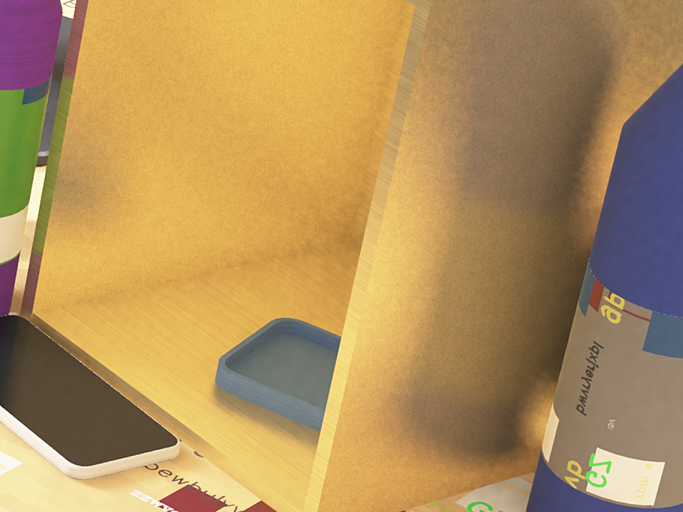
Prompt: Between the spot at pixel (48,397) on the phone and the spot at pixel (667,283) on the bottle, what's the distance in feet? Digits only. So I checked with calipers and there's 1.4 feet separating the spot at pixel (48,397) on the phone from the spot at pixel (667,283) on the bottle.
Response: 1.4

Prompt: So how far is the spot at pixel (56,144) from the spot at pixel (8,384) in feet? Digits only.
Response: 0.6

